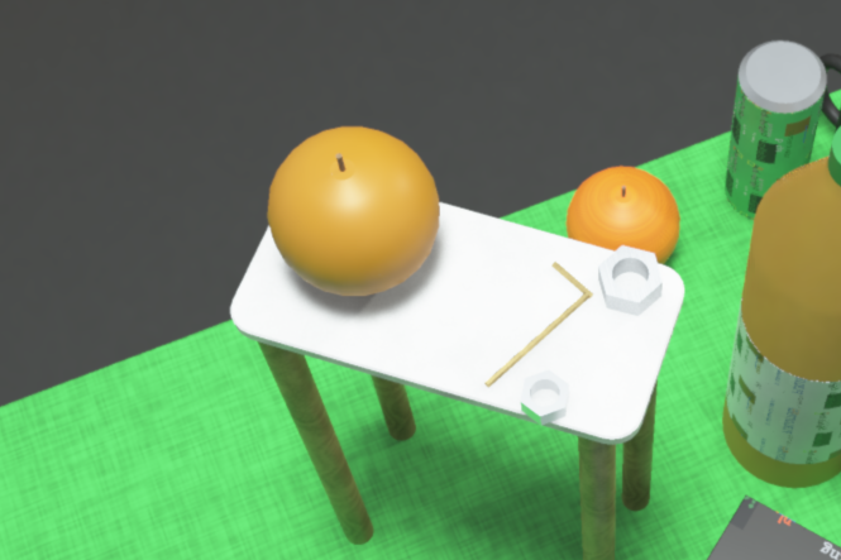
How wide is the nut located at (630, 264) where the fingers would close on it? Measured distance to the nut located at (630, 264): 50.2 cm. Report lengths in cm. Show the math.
Depth ≈ 50.2 cm, as given
Opposite edges: (601, 289), (659, 272)
Apparent span = sqrt((659 - 601)^2 + (289 - 272)^2) = 60 px
Focal length ≈ 1560 px
True span = depth * apparent span / focal length = 50.2 * 60 / 1560 = 1.9 cm
